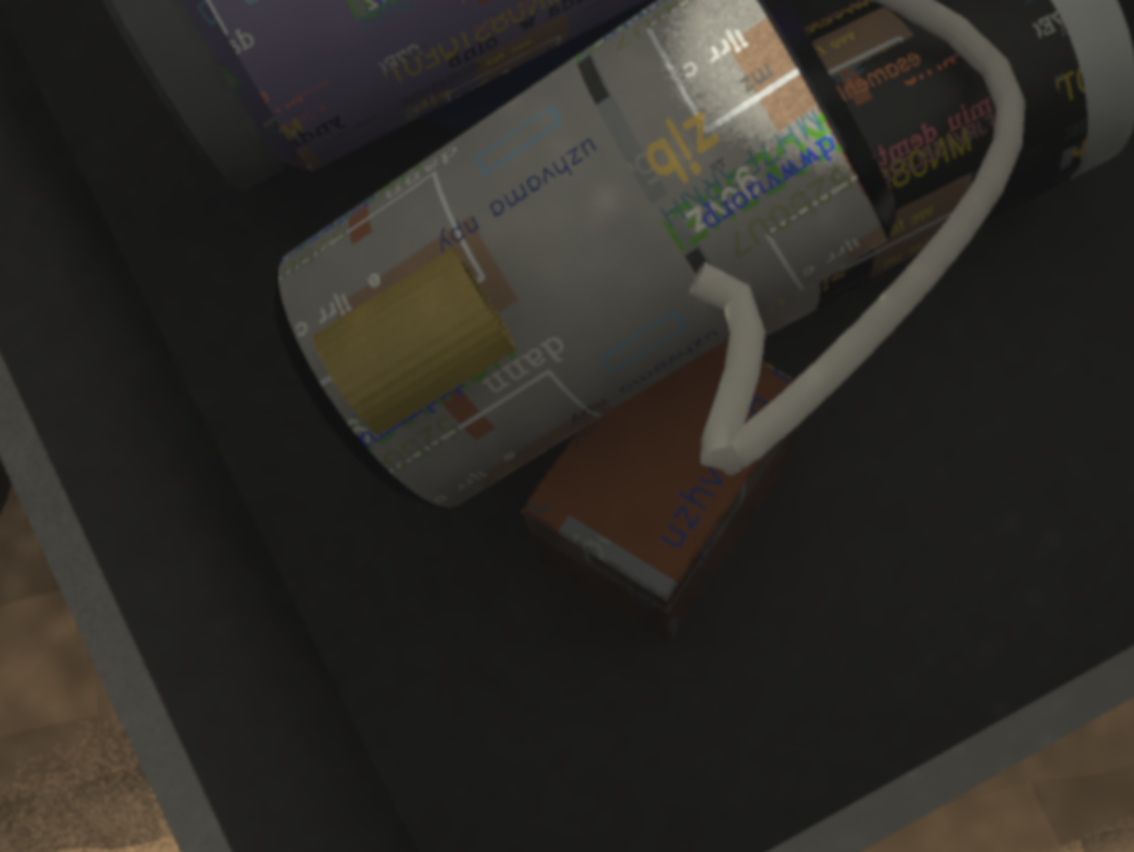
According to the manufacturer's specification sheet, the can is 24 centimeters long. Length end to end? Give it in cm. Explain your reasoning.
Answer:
Real size = 24.0 cm (your figure)
No estimate is needed, so the answer is 24.0 cm.
